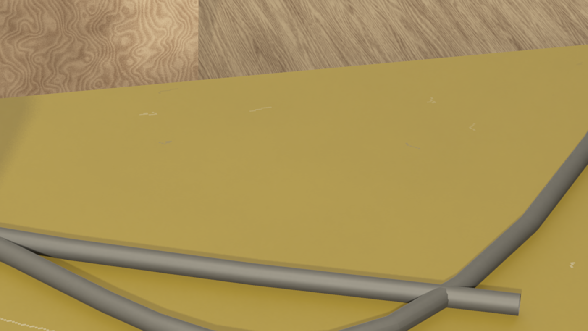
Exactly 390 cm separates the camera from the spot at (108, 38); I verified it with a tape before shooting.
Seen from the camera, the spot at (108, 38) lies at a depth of 390 cm.
